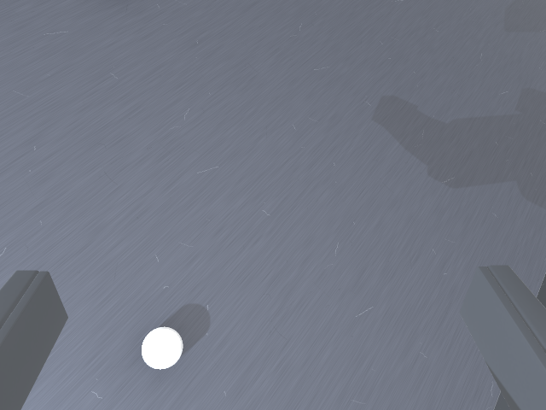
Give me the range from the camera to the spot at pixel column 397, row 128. ~0.44 metres
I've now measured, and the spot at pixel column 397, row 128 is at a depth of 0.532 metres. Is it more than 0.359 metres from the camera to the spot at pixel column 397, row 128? Yes
